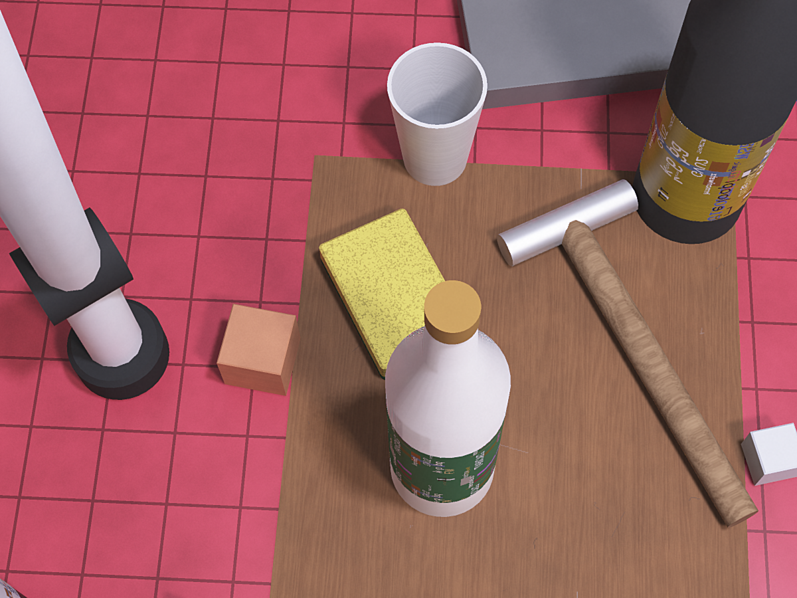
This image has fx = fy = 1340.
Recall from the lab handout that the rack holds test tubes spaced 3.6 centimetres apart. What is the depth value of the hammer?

About 99.3 centimetres.

